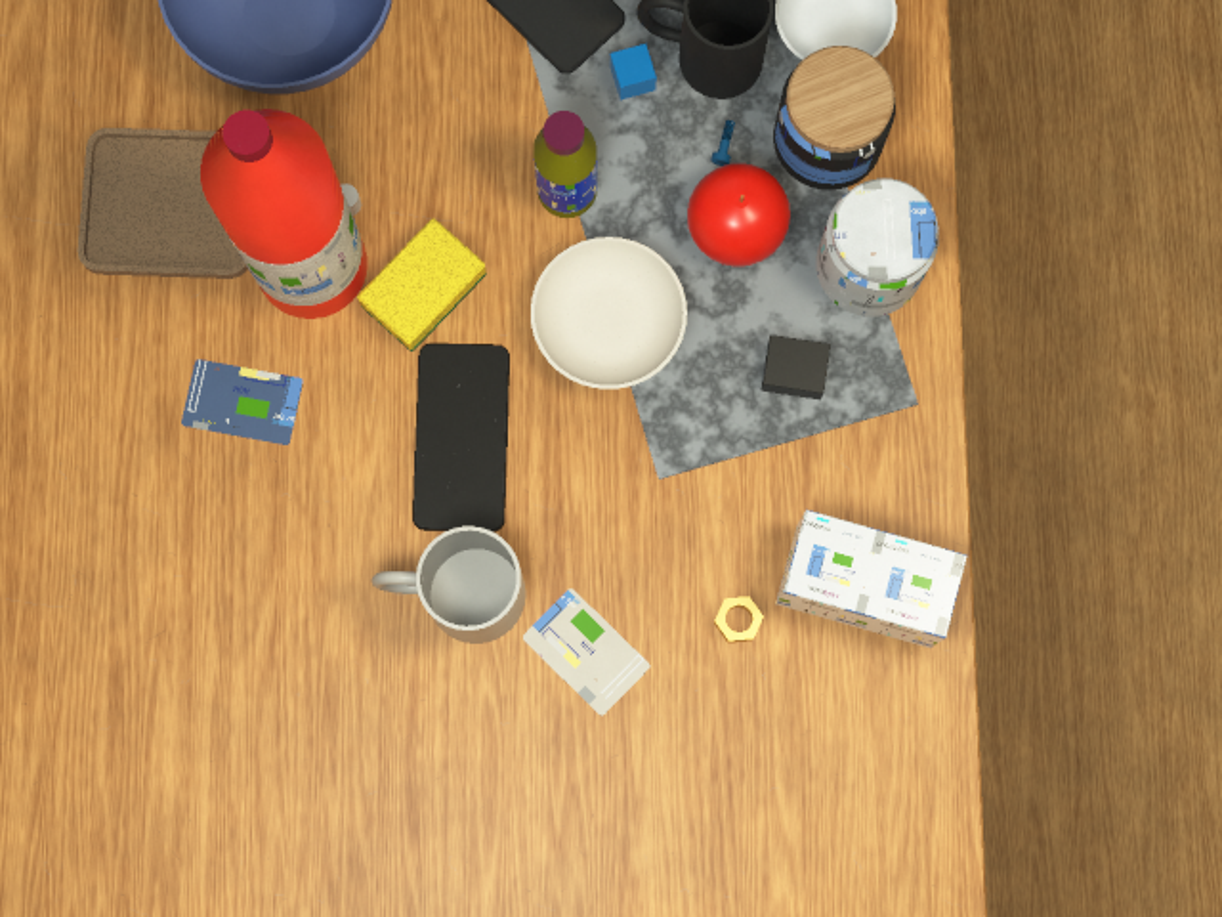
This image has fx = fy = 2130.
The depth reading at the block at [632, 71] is 1.67 meters.
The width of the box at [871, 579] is 0.08 meters.
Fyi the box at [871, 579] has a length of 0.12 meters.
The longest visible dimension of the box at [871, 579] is 0.12 meters.
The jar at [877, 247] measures 0.08 meters across.
